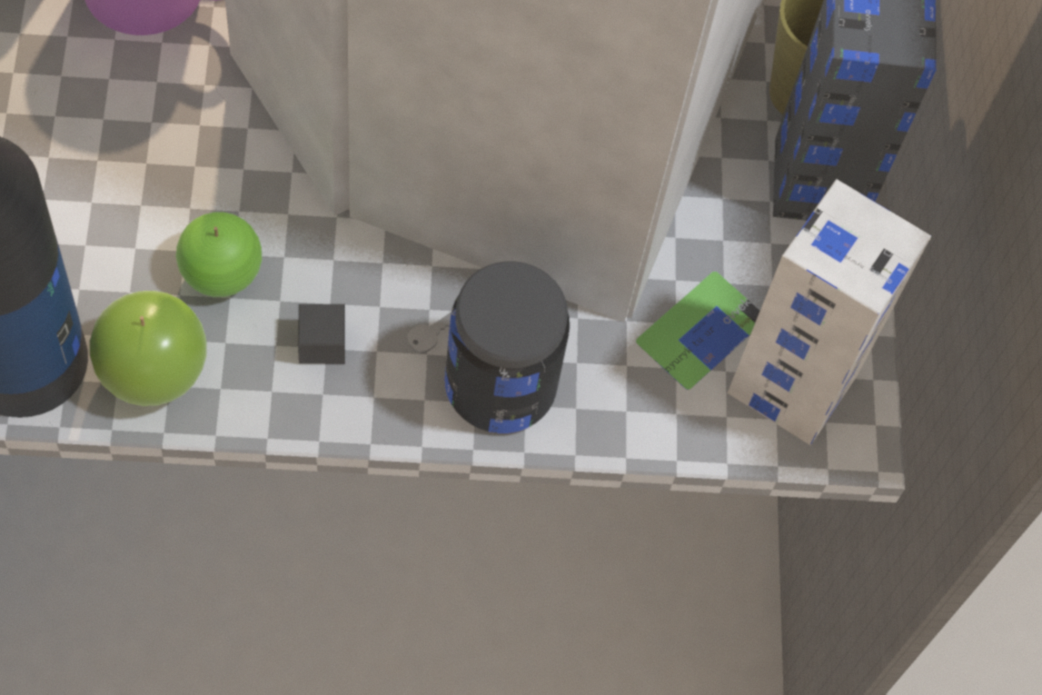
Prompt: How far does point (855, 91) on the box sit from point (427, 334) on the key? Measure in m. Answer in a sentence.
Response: The Euclidean distance from point (427, 334) on the key to point (855, 91) on the box measures 0.35 m.

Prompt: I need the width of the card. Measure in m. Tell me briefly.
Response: The width across the card works out to 0.05 m.

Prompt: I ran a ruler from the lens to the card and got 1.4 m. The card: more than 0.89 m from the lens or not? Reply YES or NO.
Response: YES

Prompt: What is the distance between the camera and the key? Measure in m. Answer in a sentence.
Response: Seen from the camera, the key lies at a depth of 1.38 m.

